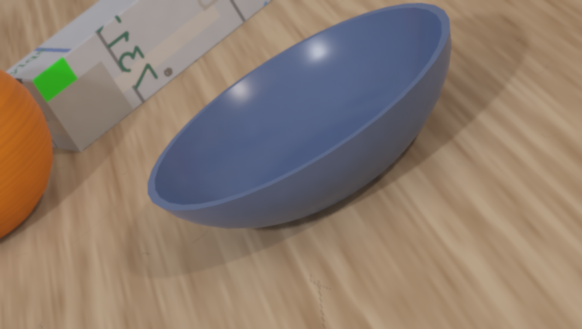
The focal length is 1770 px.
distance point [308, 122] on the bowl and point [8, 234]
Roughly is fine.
Just about 7 inches.
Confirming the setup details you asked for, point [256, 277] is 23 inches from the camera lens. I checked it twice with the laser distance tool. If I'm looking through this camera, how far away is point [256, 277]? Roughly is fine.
It's 23 inches, as stated.
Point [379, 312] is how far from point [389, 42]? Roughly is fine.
It comes to 6 inches.
